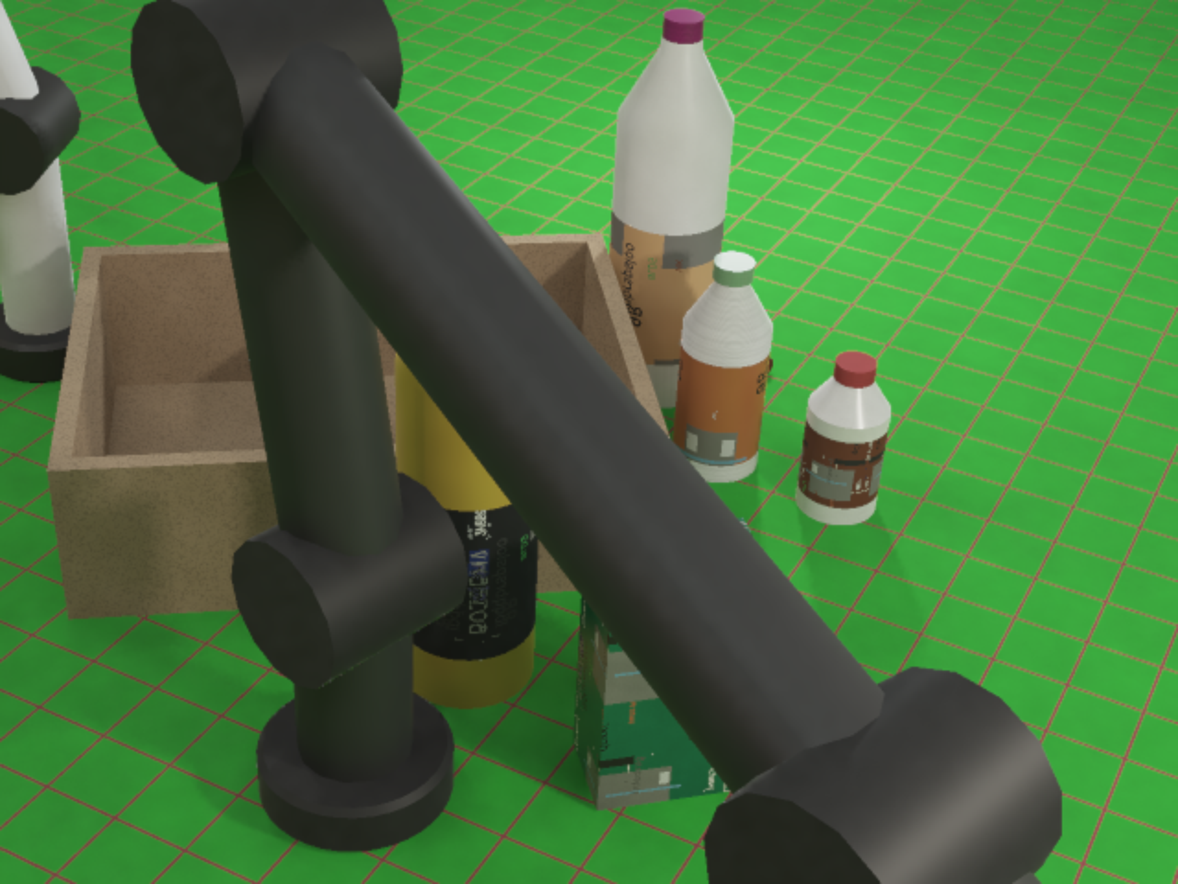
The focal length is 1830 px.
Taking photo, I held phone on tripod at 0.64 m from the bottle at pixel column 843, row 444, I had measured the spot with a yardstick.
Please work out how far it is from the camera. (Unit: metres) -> 0.64 m
